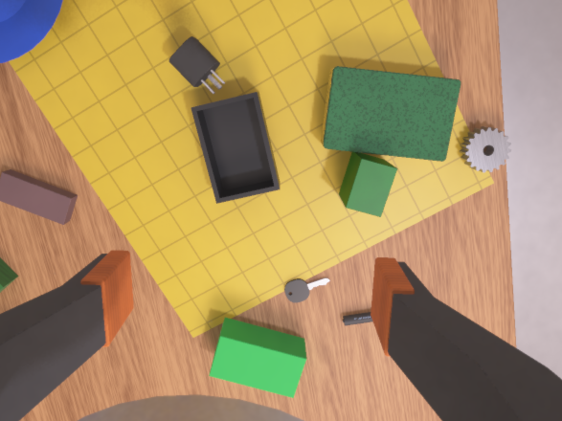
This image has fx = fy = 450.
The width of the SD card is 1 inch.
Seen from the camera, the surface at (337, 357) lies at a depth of 20 inches.
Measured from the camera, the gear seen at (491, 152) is 17 inches away.
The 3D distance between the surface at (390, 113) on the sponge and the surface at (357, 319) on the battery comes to 9 inches.
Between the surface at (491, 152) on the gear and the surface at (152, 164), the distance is 13 inches.
